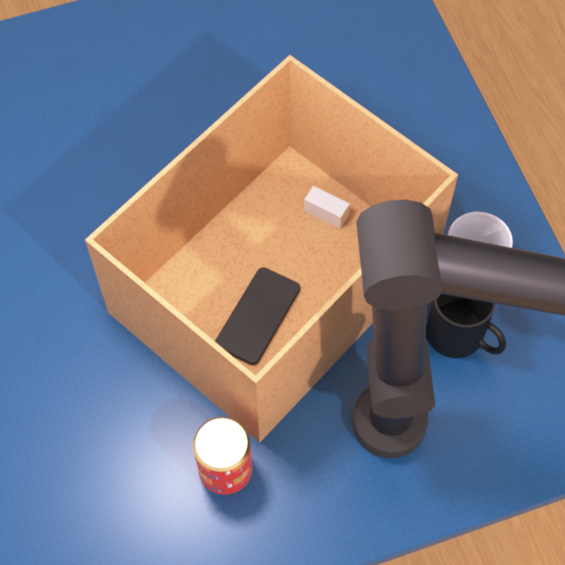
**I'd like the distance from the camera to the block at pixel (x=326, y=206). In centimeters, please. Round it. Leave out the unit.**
173

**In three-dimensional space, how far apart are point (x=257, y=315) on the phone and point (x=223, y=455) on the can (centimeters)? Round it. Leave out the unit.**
27

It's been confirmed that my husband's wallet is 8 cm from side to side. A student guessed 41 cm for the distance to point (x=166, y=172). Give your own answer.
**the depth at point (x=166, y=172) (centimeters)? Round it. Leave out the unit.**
154

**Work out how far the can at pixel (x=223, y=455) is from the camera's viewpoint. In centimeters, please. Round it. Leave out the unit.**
148

